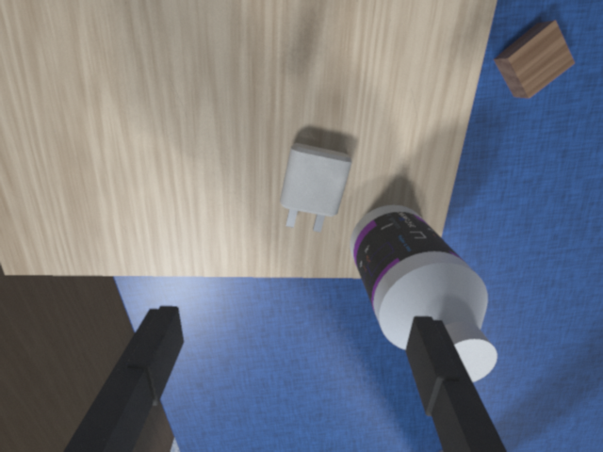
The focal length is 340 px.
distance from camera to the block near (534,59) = 0.229m
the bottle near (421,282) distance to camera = 0.193m
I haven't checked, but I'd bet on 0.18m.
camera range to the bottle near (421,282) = 0.193m
